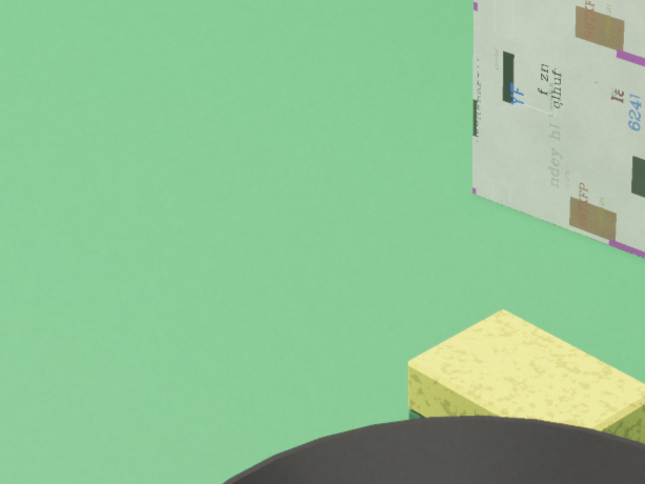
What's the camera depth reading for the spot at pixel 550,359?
about 40.9 inches

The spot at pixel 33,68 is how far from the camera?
about 52.6 inches

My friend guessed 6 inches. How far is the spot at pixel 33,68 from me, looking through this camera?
about 52.6 inches

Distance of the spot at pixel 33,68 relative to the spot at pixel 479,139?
about 10.4 inches

